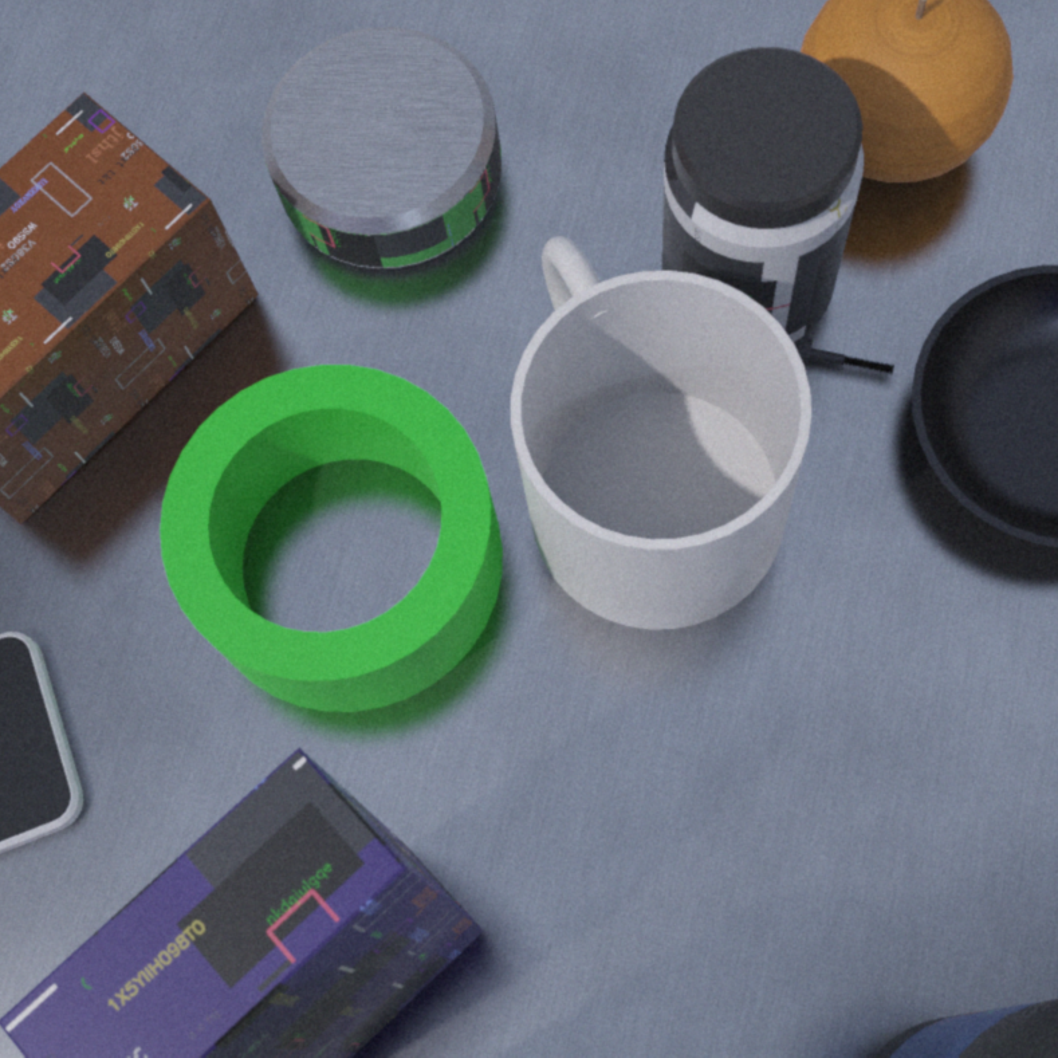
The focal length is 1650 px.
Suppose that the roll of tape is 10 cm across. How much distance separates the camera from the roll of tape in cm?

49.3 cm

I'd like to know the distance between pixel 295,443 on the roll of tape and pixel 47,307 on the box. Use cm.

8 cm

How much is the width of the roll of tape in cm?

10 cm

